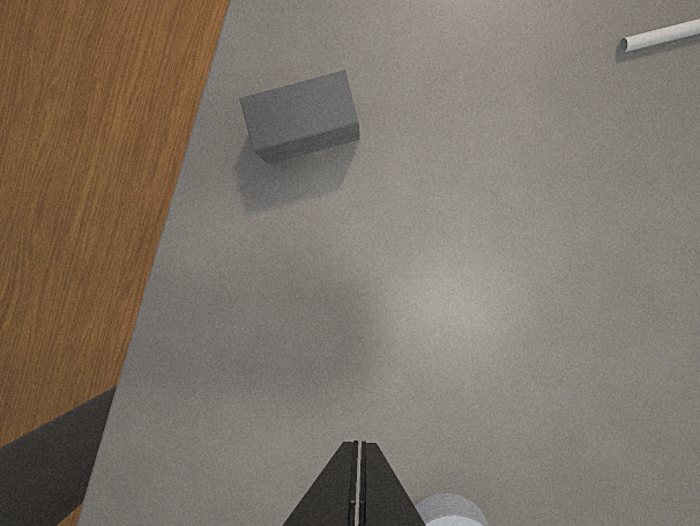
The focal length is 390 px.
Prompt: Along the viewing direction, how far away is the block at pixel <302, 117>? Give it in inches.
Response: 7.4in

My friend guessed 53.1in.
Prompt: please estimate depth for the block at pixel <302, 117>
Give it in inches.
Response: 7.4in

